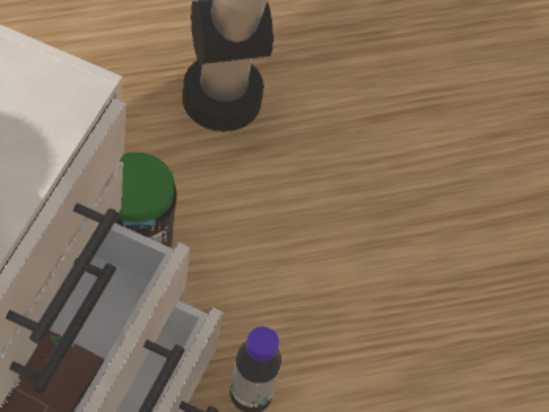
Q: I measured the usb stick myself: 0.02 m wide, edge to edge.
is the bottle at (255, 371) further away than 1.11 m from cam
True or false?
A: true
